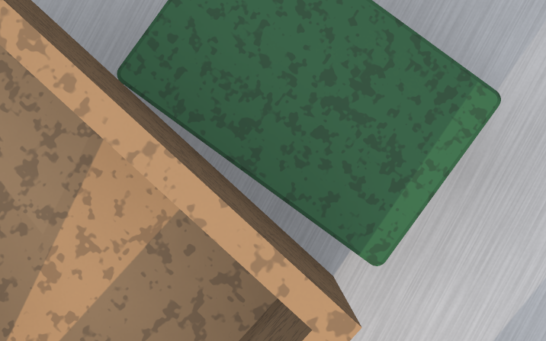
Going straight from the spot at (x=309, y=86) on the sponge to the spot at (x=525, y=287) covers 8.9 centimeters.
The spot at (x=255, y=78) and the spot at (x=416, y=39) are 4.3 centimeters apart.
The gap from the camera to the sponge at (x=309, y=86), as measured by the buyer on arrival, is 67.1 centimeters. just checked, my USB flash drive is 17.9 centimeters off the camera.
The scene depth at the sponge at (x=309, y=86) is 67.1 centimeters.
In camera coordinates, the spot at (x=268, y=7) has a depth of 67 centimeters.
